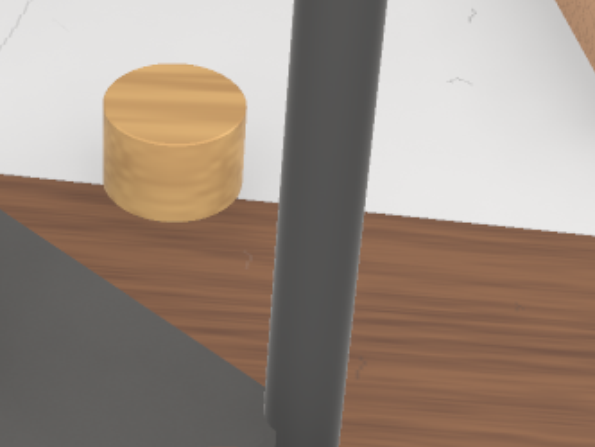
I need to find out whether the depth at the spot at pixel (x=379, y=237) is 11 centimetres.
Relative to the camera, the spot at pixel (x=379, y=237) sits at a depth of 44.2 centimetres.
